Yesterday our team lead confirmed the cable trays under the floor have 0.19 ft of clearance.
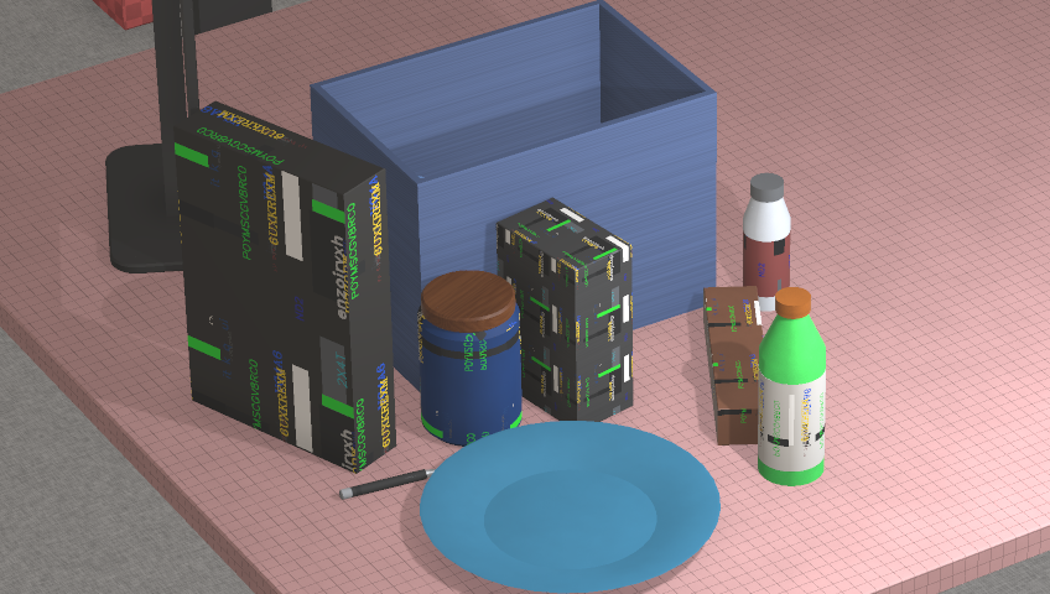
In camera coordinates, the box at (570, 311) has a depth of 13.5 ft.
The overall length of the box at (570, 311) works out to 0.6 ft.
